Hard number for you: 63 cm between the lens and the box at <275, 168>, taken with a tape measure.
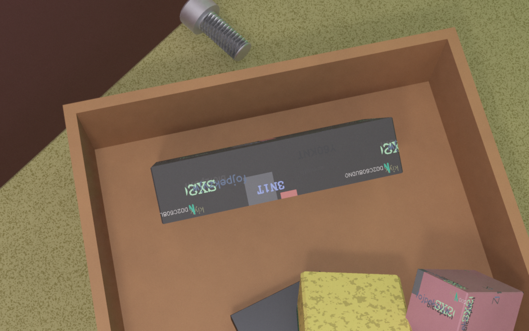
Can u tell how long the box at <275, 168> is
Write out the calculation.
Depth ≈ 63.0 cm (as stated)
Edge pixels: (155, 193), (397, 142)
Span in the image = sqrt((397 - 155)^2 + (193 - 142)^2) = 247 px
Focal length ≈ 810 px
Real span = depth * span in the image / focal length = 63.0 * 247 / 810 = 19.2 cm
